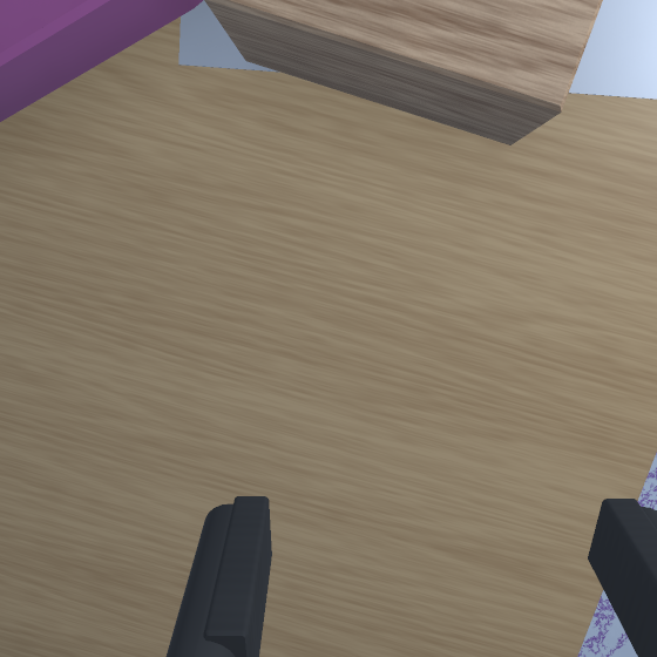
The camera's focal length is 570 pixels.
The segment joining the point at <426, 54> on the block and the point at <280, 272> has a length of 0.12 m.
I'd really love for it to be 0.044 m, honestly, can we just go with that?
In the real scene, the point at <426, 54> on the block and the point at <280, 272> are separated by 0.12 m, point to point.
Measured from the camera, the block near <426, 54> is 0.186 m away.
